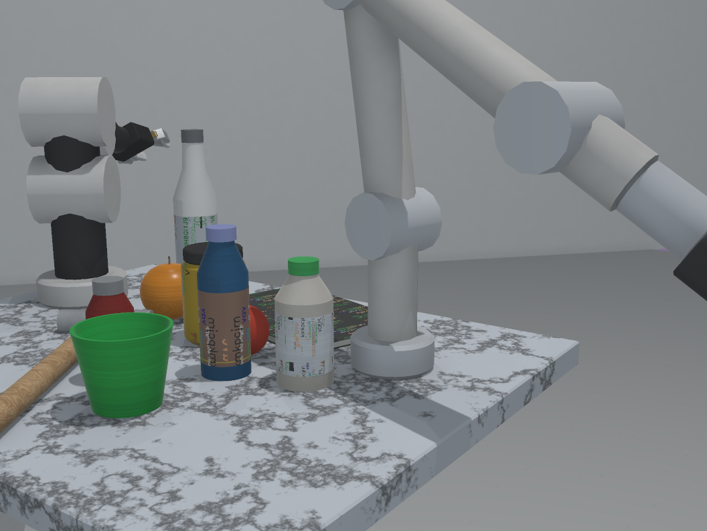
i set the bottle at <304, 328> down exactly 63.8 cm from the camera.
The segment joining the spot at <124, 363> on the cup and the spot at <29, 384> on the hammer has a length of 9 cm.
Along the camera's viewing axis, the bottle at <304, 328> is 63.8 cm out.
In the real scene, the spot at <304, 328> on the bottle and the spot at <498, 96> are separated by 24.1 cm, point to point.
